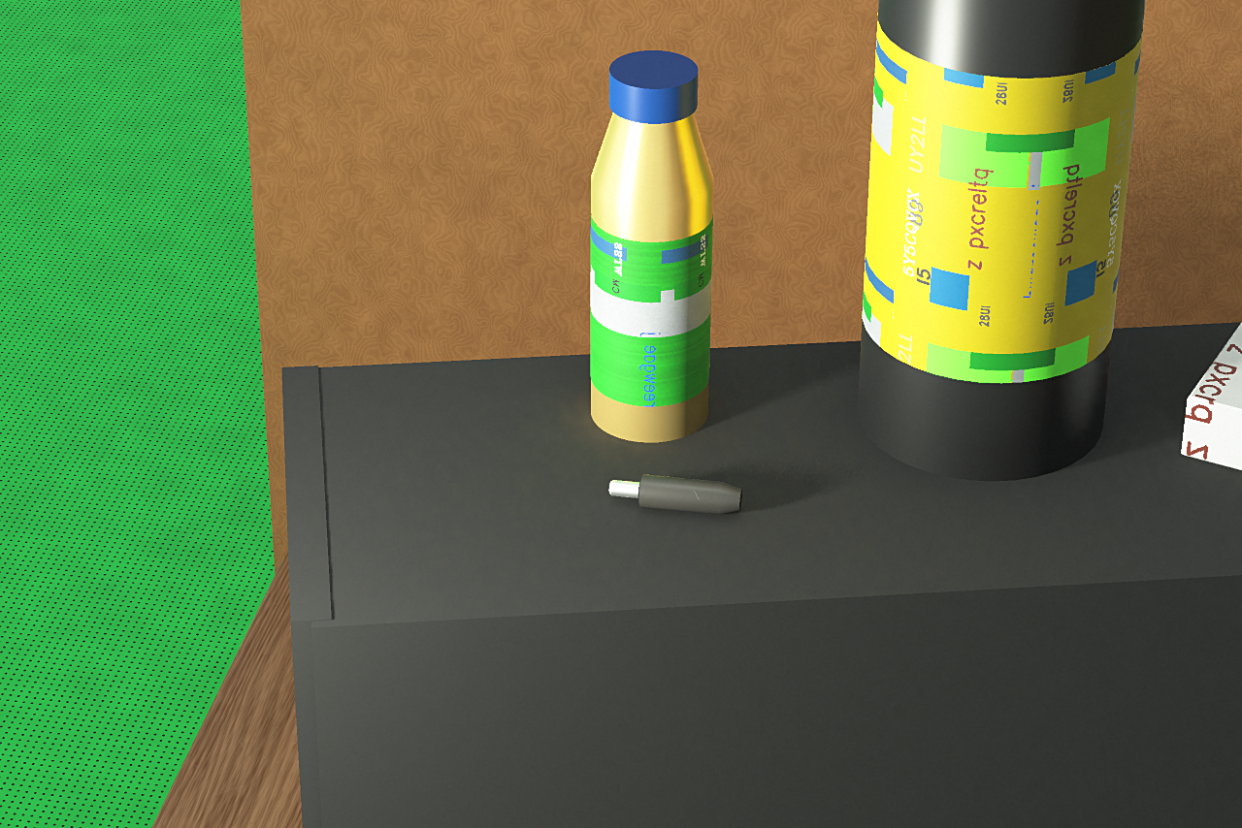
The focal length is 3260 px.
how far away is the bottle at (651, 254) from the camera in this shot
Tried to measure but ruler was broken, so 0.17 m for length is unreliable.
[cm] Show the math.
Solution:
True size ≈ 14.0 cm
Endpoints: (652, 50), (652, 441)
Apparent size = 441 - 50 = 391 px
Depth = focal length × true size / apparent size = 3260 × 14.0 / 391 = 116.7 cm
